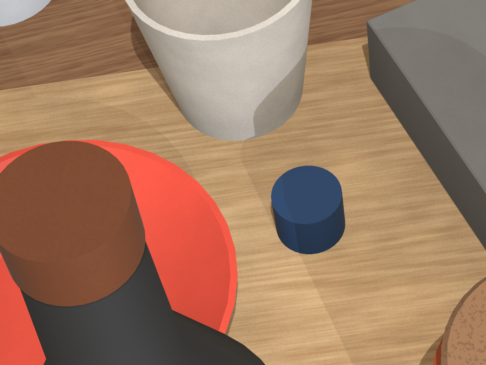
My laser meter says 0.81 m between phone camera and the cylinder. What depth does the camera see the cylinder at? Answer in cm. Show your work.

Distance from the camera ≈ 81.0 cm (as stated)
There's nothing to calculate: the depth is 81.0 cm.
